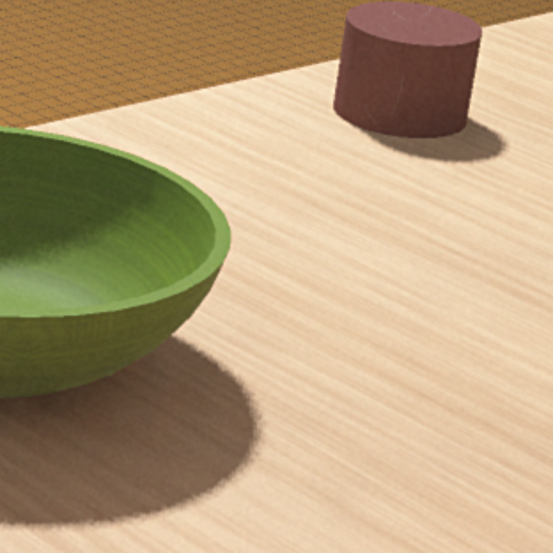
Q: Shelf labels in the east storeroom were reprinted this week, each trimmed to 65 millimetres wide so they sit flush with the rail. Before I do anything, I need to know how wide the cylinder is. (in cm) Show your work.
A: Depth ≈ 61.7 cm
Edges: (341, 60), (474, 80)
Span in the image = √((474 − 341)² + (80 − 60)²) = 134 px
Focal length ≈ 2470 px
Physical span = depth × span in the image / focal length = 61.7 × 134 / 2470 = 3.3 cm
